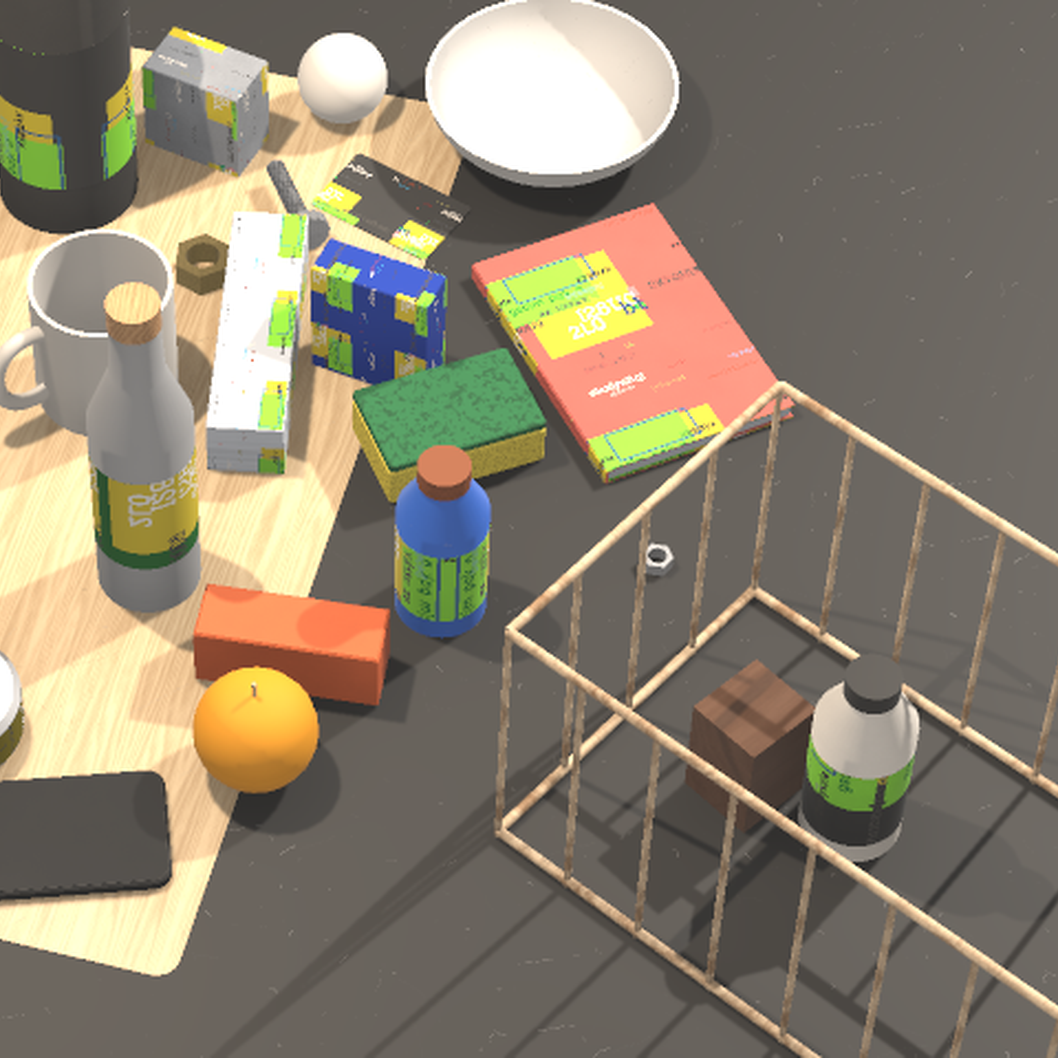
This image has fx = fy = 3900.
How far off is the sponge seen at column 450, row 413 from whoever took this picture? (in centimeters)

229 centimetres

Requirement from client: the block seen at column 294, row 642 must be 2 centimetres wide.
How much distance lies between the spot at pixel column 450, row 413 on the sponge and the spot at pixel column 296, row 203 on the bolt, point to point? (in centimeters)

21 centimetres

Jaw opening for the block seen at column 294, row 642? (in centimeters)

4 centimetres

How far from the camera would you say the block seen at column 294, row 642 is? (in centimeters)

217 centimetres

